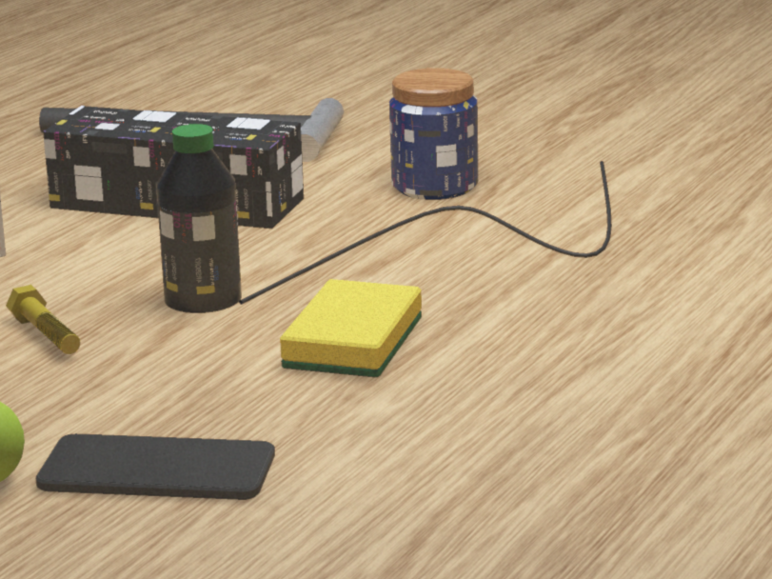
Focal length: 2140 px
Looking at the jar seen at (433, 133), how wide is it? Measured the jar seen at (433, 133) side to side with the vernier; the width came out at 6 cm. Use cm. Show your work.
Real span ≈ 6.0 cm (given)
Answer: 6.0 cm
